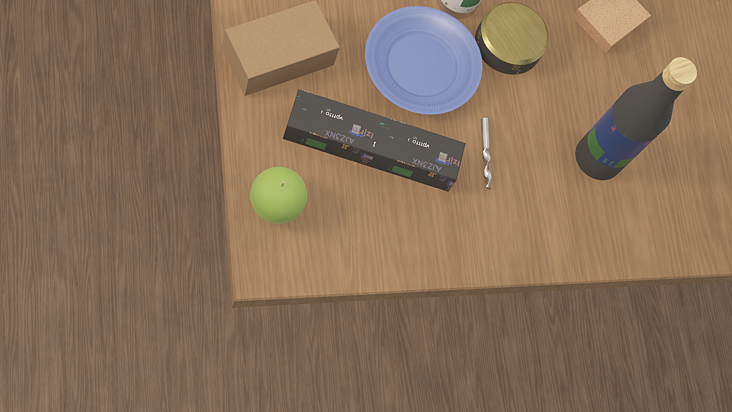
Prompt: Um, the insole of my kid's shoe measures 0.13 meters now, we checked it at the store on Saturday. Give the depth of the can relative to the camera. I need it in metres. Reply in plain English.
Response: Close to 1.42 meters.

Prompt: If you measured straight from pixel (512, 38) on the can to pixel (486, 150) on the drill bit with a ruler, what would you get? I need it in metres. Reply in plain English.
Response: Close to 0.14 meters.

